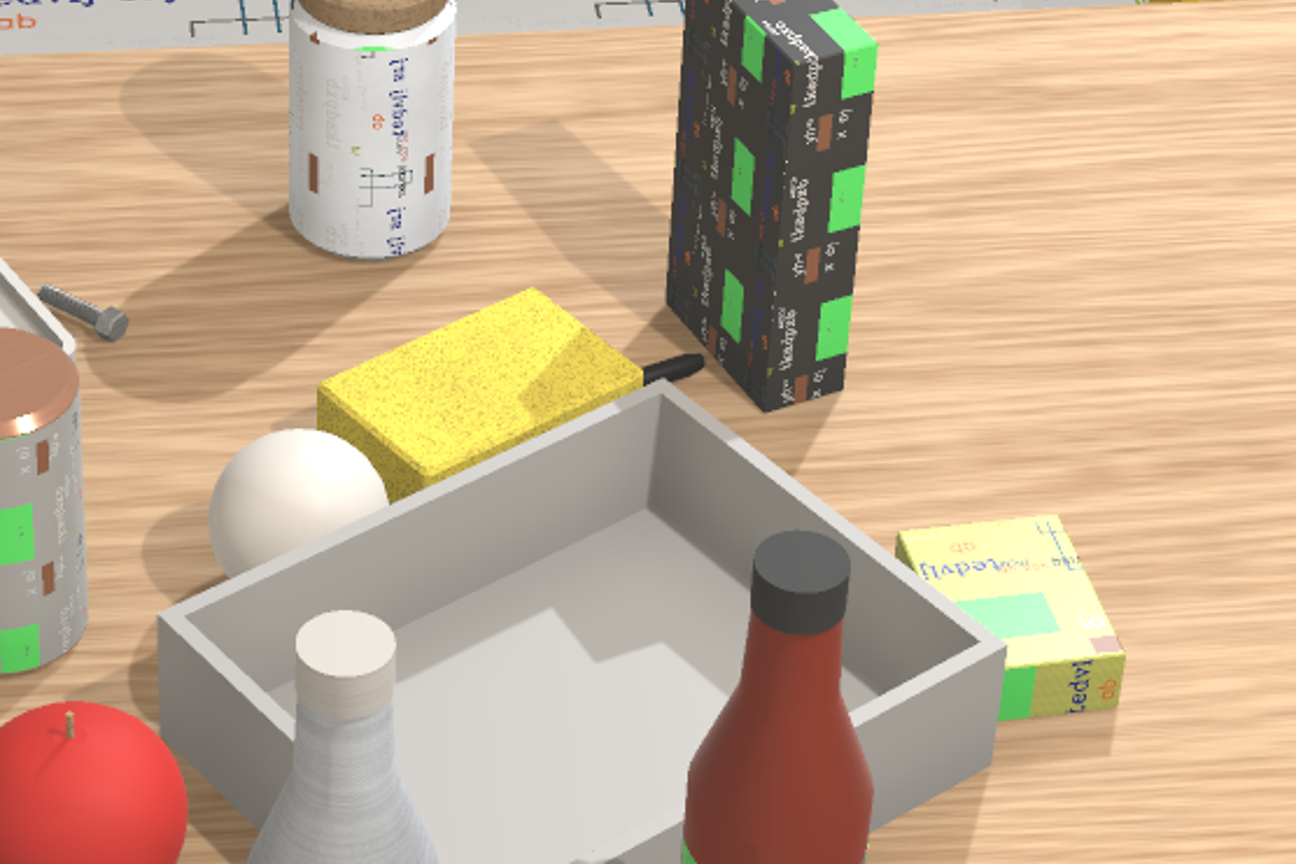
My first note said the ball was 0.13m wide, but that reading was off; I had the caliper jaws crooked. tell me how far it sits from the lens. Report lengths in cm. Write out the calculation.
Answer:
Real span ≈ 6.4 cm
Endpoints: (209, 525), (361, 454)
Span in pixels = √((361 − 209)² + (525 − 454)²) = 168 px
Focal length ≈ 4090 px
Depth = focal length × real span / span in pixels = 4090 × 6.4 / 168 = 155.8 cm
